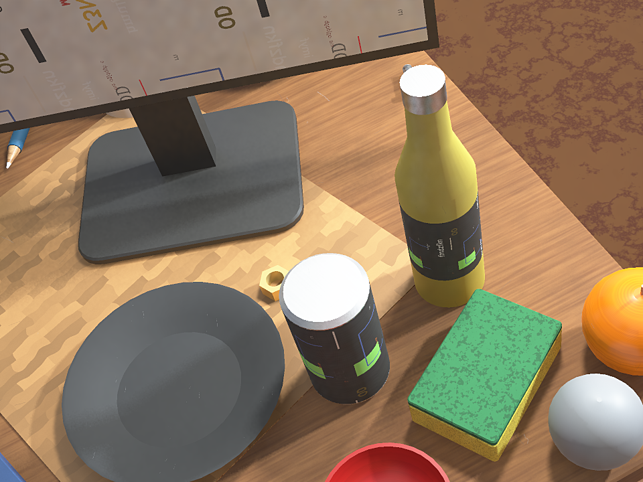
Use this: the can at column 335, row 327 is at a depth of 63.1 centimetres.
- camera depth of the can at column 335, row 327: 63.1 centimetres
